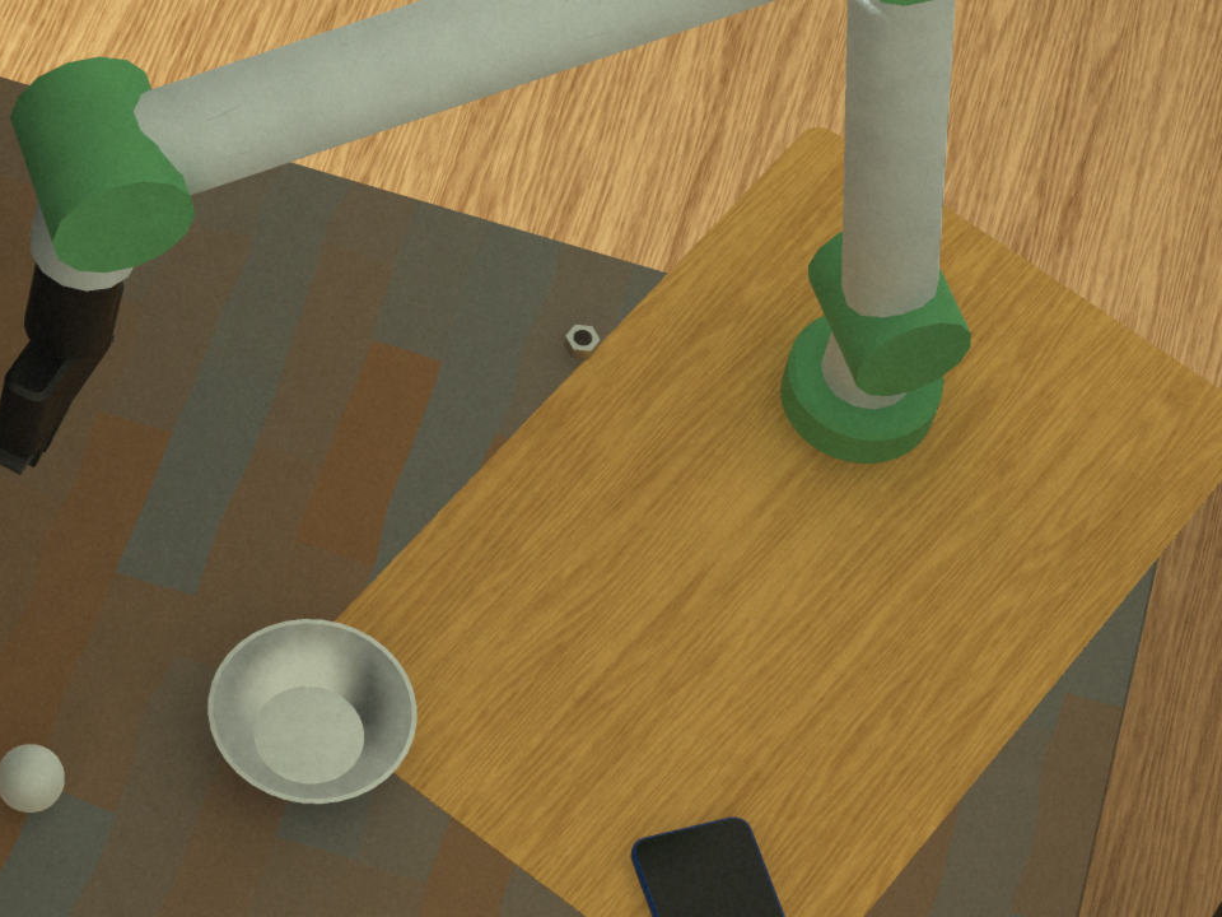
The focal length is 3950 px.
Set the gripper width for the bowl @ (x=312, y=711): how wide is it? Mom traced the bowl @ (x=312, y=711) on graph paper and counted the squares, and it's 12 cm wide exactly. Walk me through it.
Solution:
True size ≈ 12.0 cm (as stated)
Answer: 12.0 cm
